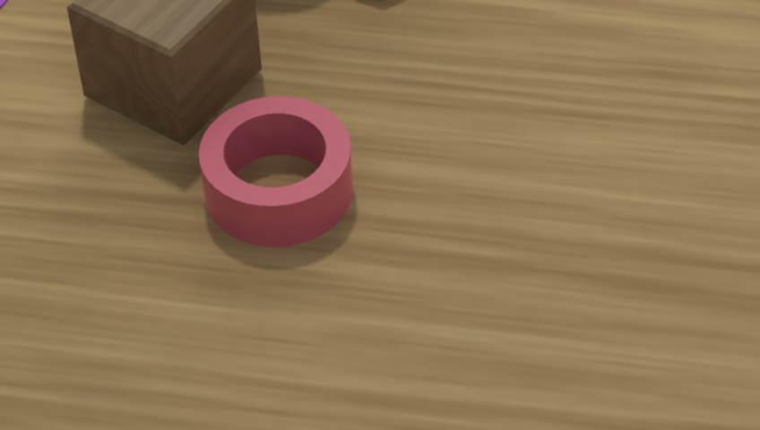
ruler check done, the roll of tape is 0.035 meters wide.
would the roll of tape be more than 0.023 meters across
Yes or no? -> yes
